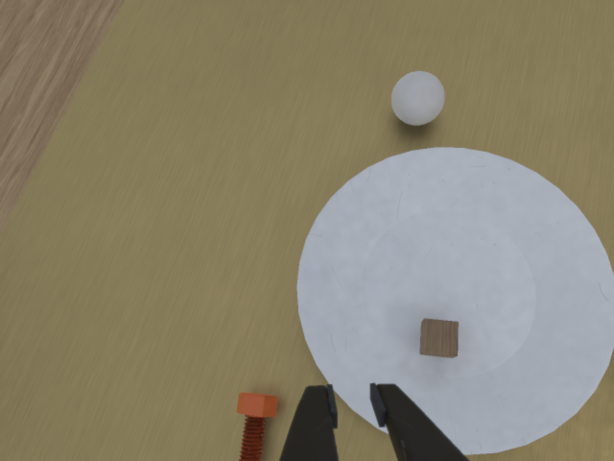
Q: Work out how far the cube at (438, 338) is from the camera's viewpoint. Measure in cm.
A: 31.8 cm.
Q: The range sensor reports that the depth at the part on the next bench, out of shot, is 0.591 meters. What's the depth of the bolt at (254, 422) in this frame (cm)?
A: 32.4 cm.
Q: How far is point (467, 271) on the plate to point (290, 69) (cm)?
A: 24.2 cm.
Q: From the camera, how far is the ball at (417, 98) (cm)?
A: 36.6 cm.
